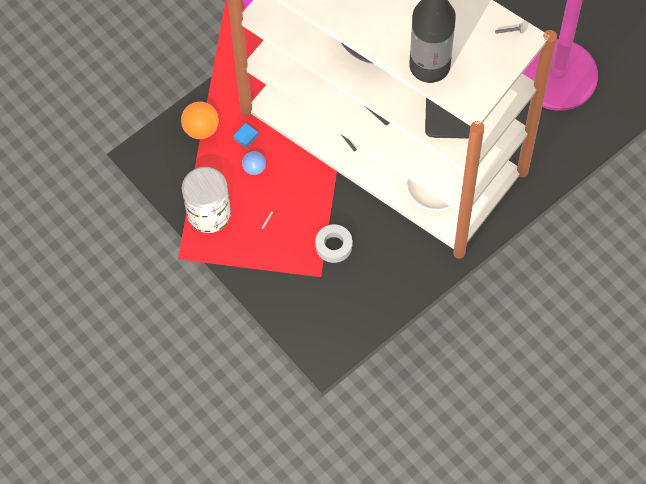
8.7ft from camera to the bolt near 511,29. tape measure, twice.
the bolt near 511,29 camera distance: 8.7ft.
